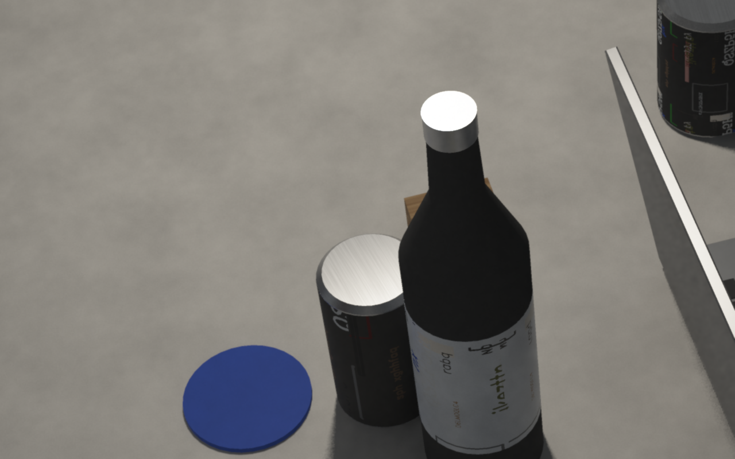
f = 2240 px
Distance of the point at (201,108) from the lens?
5.4 ft
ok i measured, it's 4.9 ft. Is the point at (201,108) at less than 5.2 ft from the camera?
Yep
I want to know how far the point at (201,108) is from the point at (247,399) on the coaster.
0.8 ft
